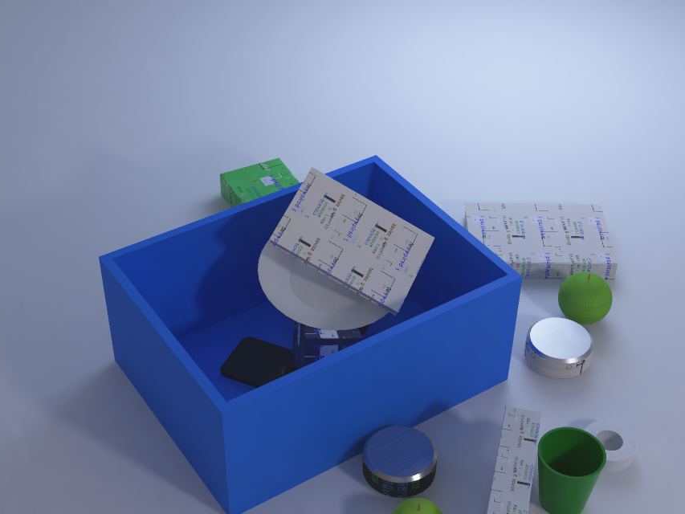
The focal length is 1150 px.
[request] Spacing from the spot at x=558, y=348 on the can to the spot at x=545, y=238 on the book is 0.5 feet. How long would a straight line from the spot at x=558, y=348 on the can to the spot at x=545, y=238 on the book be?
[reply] 0.5 feet
